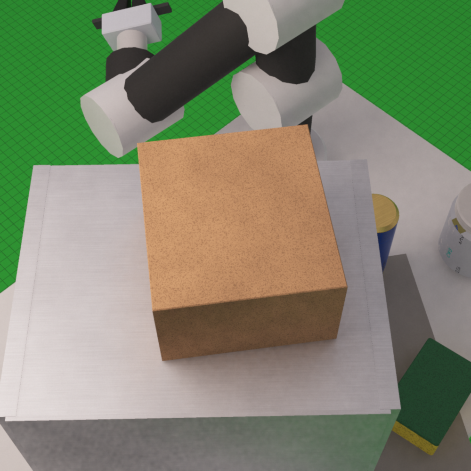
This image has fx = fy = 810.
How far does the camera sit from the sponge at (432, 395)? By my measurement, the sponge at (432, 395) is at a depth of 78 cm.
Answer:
78 cm
